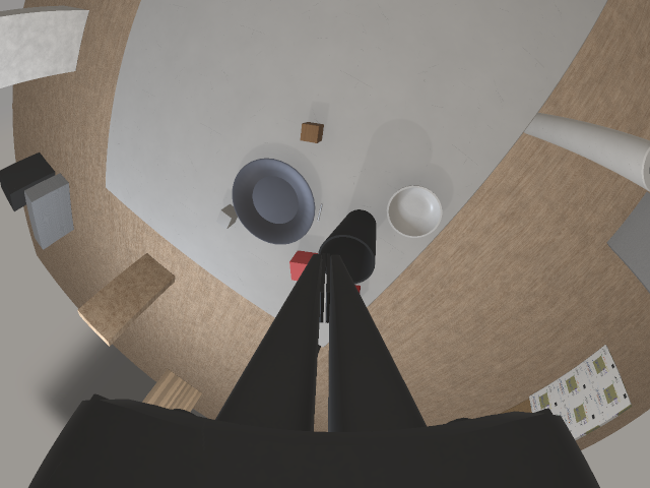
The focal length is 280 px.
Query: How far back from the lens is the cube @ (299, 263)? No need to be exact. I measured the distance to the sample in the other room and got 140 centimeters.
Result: 48 centimeters
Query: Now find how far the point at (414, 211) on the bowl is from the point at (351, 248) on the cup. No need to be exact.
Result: 12 centimeters
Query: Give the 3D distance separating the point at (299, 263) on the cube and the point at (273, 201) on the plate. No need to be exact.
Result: 12 centimeters
